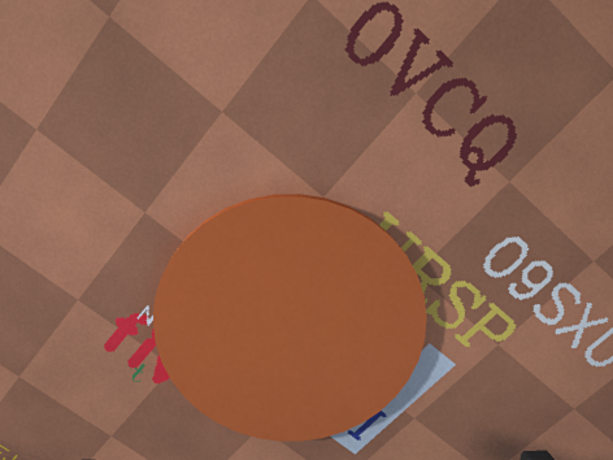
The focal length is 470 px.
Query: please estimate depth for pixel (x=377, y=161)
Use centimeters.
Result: roughly 14 centimetres
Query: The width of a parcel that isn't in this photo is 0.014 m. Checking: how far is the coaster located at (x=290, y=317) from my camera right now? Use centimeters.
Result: roughly 14.9 centimetres
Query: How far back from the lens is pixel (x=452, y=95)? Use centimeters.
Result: roughly 13.6 centimetres
